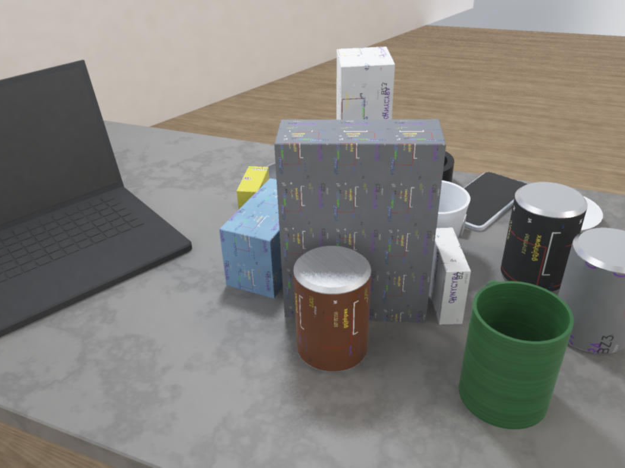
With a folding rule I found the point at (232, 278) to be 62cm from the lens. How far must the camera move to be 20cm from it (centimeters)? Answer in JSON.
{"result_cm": 42}
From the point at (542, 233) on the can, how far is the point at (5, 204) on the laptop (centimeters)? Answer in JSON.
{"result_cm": 60.8}
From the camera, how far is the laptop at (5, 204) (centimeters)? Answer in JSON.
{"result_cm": 70.6}
